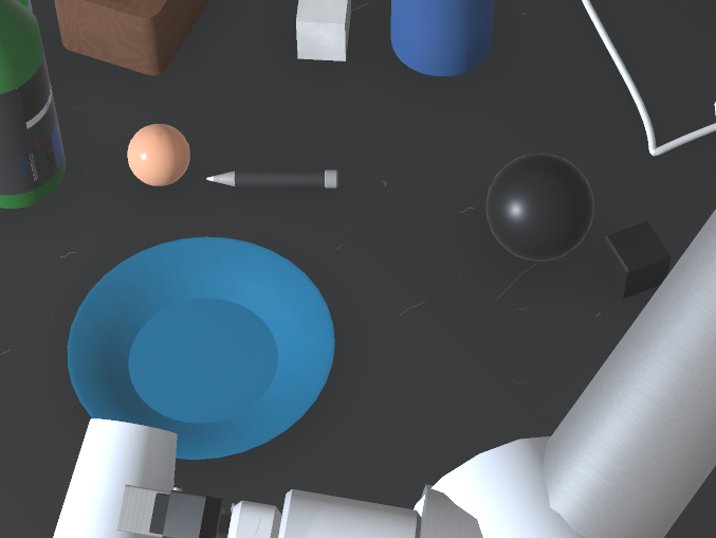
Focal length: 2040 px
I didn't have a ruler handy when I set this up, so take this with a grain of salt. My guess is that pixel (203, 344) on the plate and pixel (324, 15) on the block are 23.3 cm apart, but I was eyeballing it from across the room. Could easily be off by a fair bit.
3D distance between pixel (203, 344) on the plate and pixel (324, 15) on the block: 27.1 cm
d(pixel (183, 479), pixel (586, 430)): 29.7 cm
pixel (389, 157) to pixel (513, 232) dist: 13.7 cm
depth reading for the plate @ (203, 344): 133.5 cm
